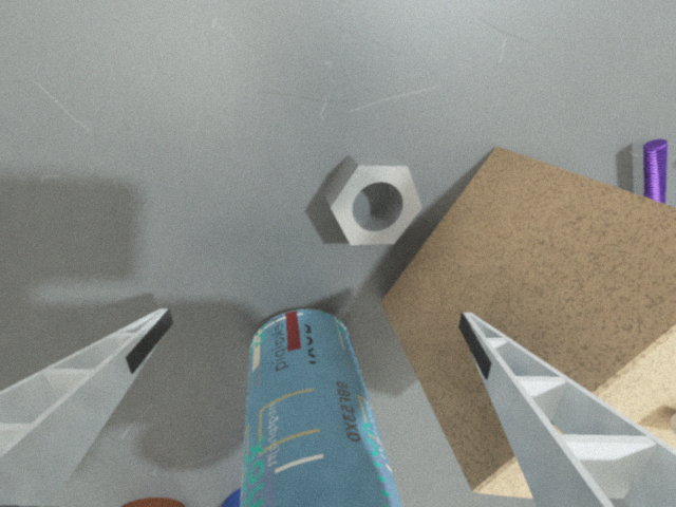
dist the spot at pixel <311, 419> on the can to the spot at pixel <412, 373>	11.5 centimeters
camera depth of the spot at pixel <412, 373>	20.5 centimeters
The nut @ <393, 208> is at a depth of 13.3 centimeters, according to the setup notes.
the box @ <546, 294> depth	9.6 centimeters
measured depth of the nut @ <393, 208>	13.3 centimeters
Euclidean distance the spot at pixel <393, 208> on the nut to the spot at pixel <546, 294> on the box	6.2 centimeters
